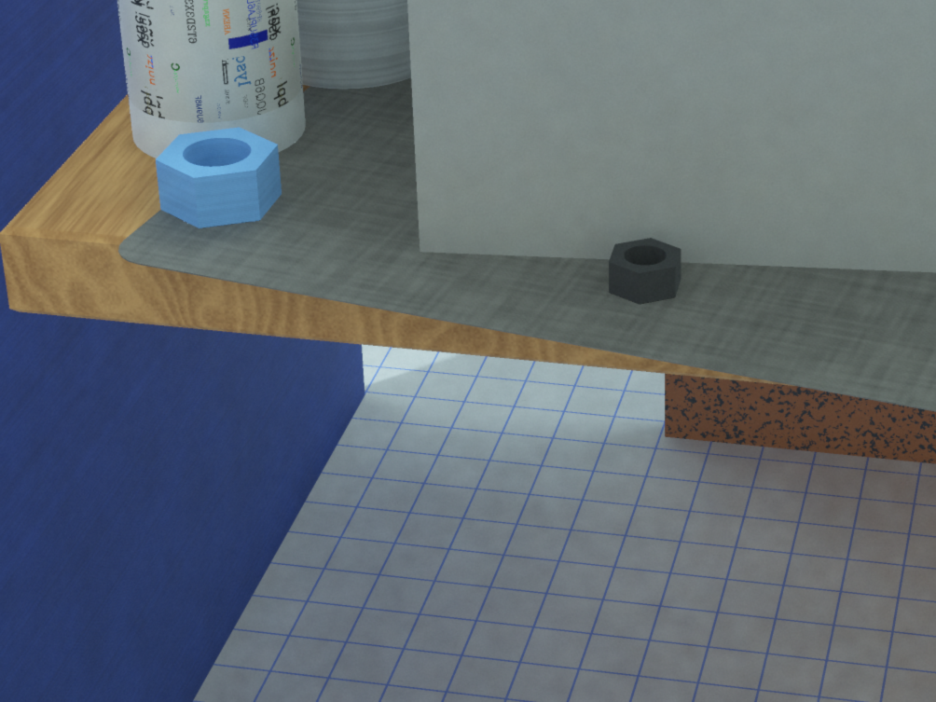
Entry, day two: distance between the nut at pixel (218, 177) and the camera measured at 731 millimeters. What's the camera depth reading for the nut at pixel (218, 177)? 731 millimeters
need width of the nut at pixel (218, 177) 36 millimeters
